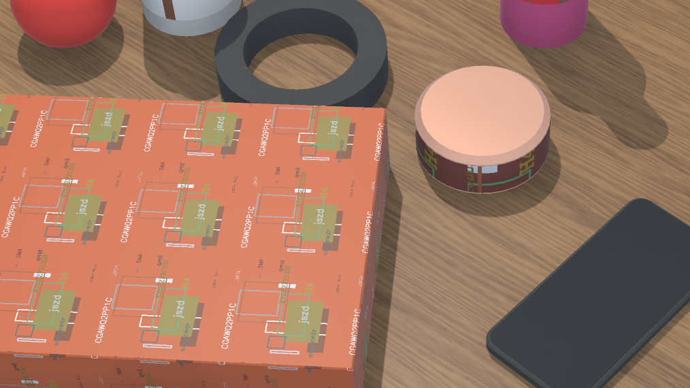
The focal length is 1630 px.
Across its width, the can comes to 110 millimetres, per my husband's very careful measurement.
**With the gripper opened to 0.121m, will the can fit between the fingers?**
yep

